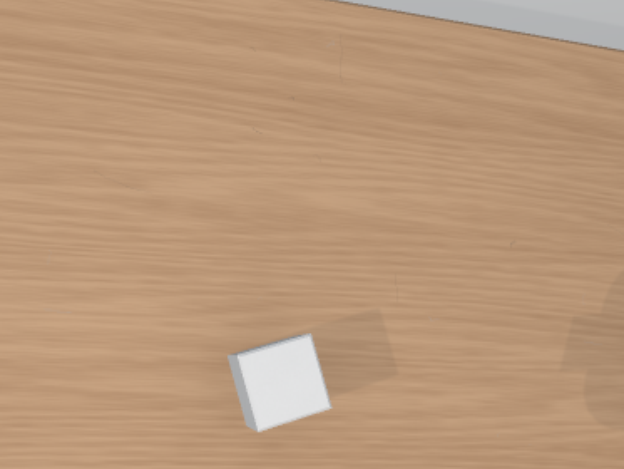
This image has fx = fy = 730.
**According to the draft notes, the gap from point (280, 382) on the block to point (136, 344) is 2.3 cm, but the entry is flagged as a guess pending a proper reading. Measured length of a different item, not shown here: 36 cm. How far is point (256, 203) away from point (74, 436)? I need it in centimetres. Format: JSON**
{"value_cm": 8.8}

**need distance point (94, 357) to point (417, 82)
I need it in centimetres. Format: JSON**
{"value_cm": 13.9}

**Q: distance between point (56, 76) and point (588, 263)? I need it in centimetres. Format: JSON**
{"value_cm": 18.8}

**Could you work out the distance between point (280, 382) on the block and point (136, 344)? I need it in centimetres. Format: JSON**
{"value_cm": 4.6}

